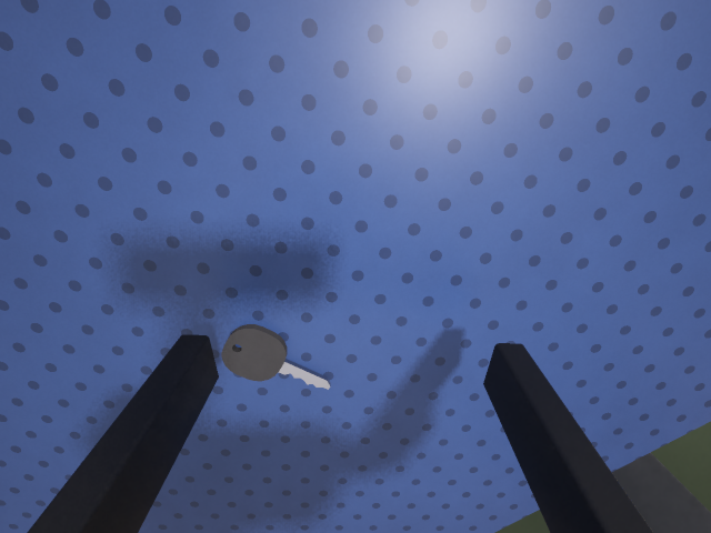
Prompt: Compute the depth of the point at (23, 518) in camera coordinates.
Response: 17 centimeters

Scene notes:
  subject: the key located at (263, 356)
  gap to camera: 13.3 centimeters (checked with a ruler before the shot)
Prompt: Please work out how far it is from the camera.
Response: 13.3 centimeters

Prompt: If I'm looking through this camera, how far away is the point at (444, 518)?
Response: 18.2 centimeters

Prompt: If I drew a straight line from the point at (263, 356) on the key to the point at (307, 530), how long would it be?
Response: 12.8 centimeters

